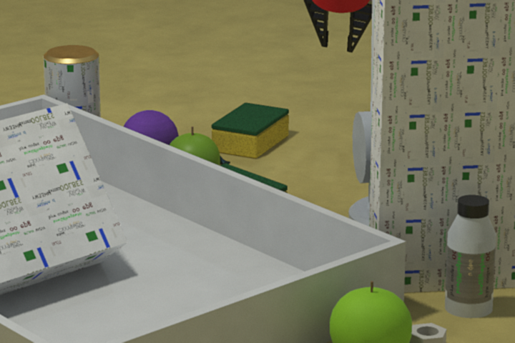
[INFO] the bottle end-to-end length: 0.12 metres
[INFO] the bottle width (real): 0.04 metres
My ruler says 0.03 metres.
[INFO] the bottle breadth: 0.03 metres
